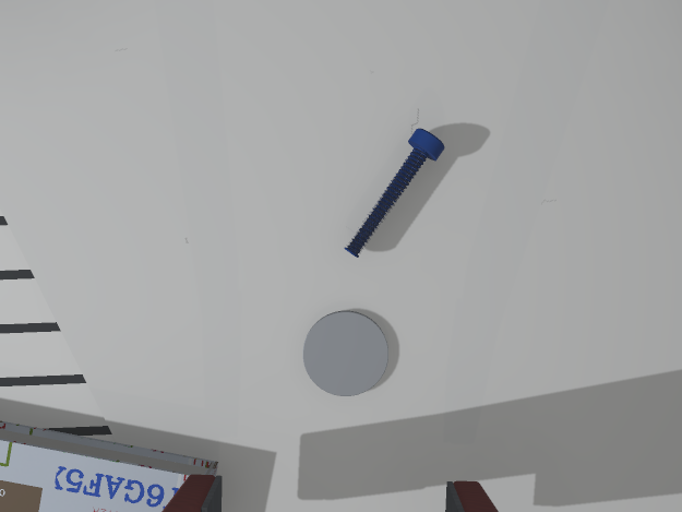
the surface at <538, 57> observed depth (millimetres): 150
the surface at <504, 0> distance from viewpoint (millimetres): 149
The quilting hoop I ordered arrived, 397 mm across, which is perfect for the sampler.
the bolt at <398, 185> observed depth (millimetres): 146
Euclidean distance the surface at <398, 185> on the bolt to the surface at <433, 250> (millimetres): 22
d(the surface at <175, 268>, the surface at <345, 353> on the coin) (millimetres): 55
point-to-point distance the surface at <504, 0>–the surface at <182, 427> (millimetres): 153
